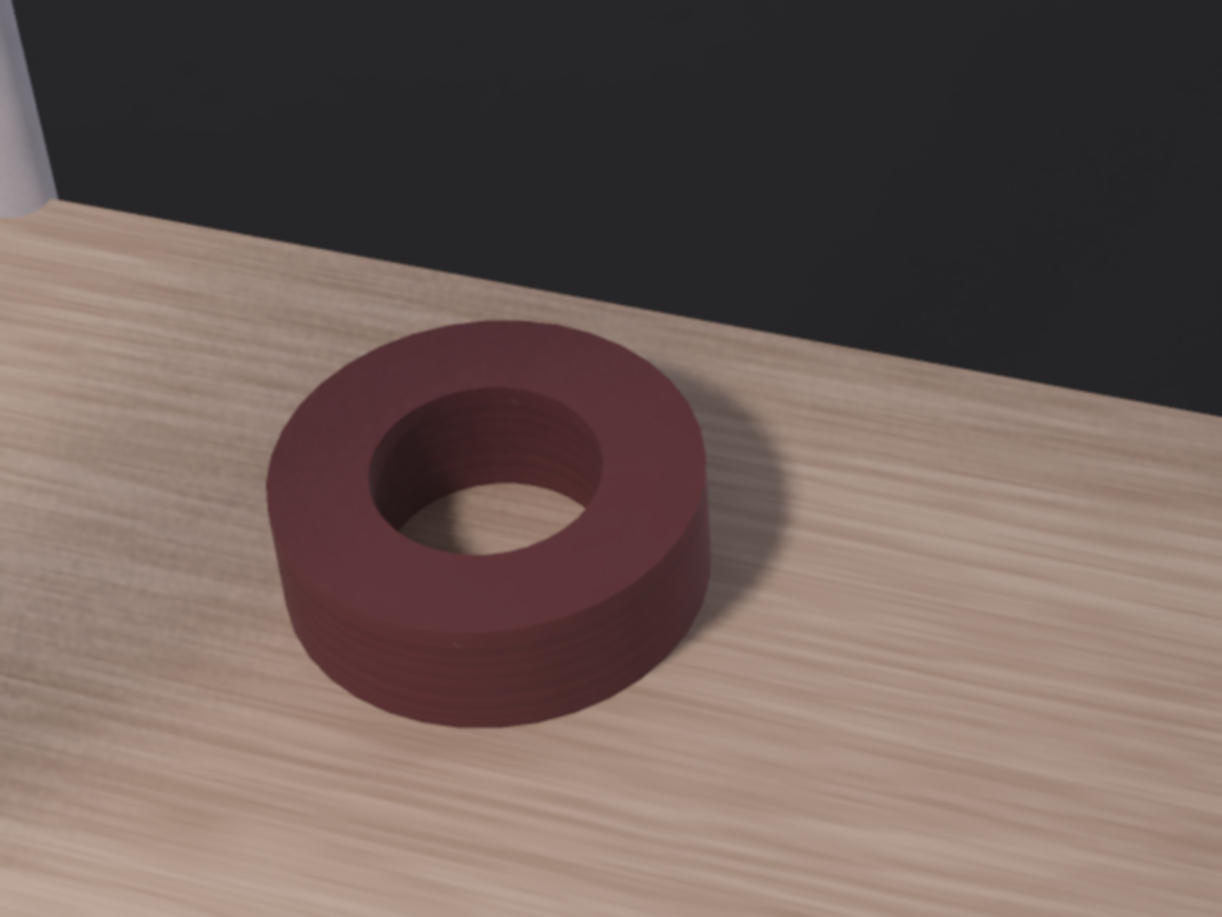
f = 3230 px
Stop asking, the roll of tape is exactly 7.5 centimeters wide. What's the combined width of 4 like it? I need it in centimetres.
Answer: 30
